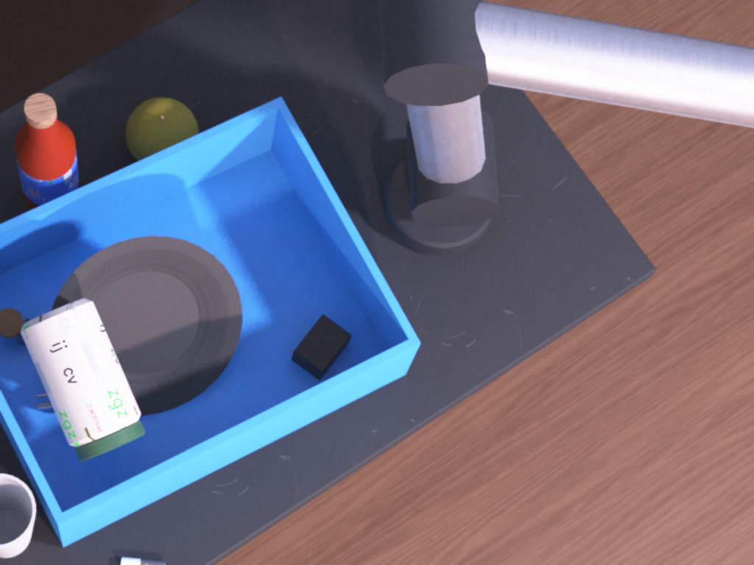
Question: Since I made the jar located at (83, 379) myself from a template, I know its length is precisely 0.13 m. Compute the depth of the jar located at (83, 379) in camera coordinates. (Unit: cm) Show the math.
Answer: Real span = 13.0 cm (given)
Opposite edges: (53, 310), (113, 448)
Apparent span = √((113 - 53)² + (448 - 310)²) = 150 px
Focal length ≈ 1880 px
Distance from the camera = focal length × real span / apparent span = 1880 × 13.0 / 150 = 162.9 cm
